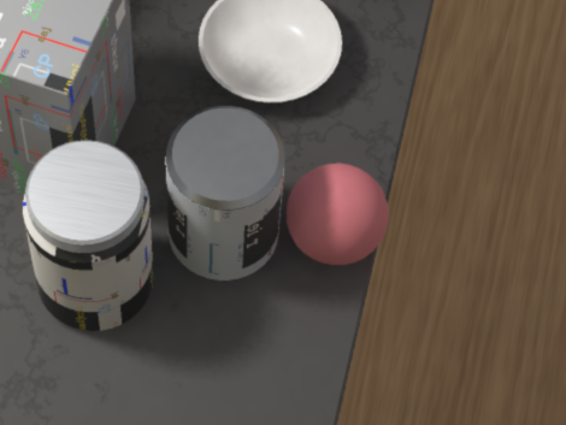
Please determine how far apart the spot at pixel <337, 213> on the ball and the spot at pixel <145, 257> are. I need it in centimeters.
Close to 12.7 cm.
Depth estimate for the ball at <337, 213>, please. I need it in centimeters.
I'd estimate 109.1 cm.
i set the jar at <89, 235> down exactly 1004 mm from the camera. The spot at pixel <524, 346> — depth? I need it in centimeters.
211.8 cm.
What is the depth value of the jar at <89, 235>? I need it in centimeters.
The answer is 100.4 cm.
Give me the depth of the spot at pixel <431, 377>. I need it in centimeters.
Depth: 209.4 cm.
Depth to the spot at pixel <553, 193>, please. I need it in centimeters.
221.8 cm from the camera.
